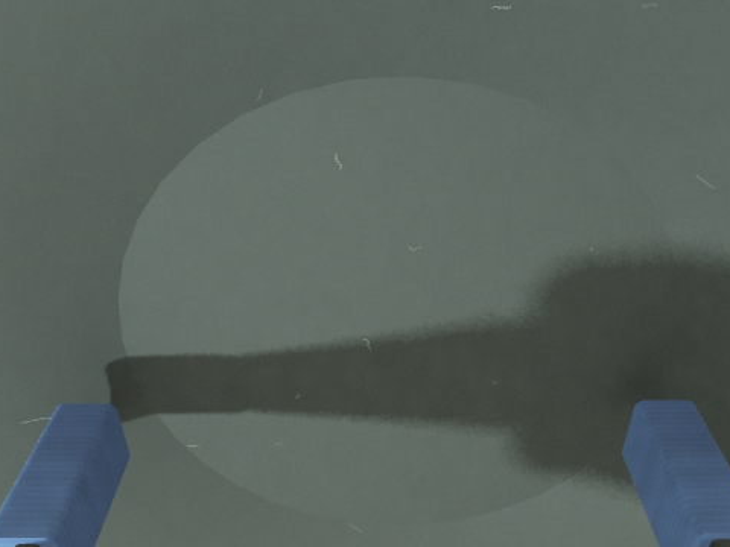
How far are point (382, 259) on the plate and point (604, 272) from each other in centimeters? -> 3.7 cm
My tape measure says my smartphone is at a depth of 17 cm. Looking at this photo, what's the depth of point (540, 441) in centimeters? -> 13.3 cm
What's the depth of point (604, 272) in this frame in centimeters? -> 11.1 cm
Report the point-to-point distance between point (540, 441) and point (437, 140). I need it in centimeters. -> 6.6 cm
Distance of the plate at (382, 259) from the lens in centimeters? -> 11.1 cm
